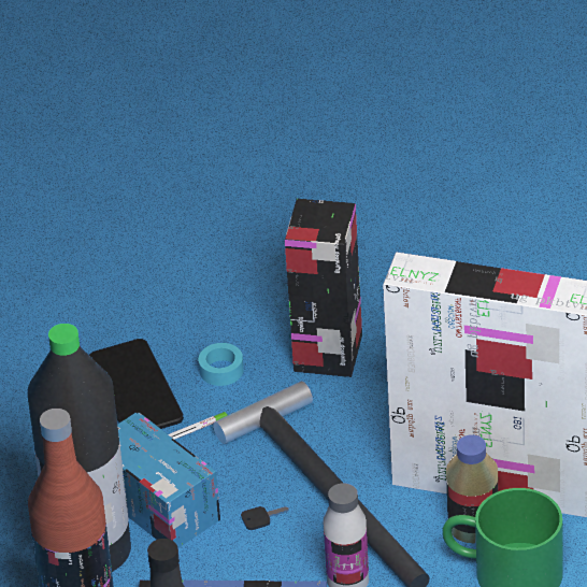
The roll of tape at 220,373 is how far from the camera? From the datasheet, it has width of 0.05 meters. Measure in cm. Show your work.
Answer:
Physical size = 5.0 cm (your figure)
Endpoints: (199, 364), (242, 364)
Size in the image = 242 - 199 = 43 px
Focal length ≈ 3970 px
Depth = focal length · physical size / size in the image = 3970 · 5.0 / 43 = 461.6 cm
